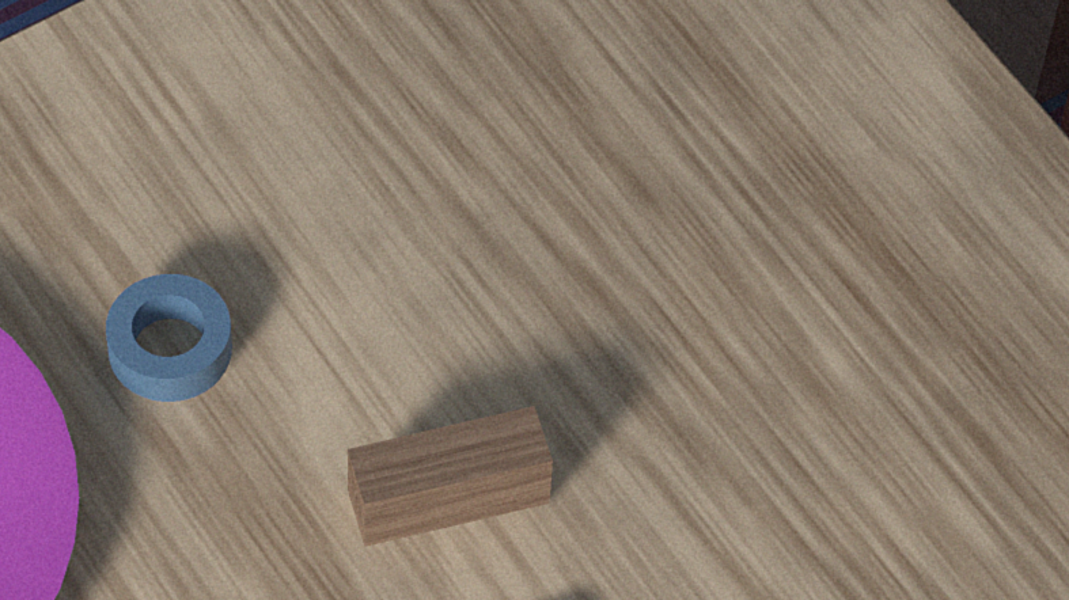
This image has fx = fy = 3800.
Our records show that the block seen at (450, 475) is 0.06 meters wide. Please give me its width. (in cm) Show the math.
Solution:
True size ≈ 6.0 cm (from the question)
So the width is 6.0 cm.
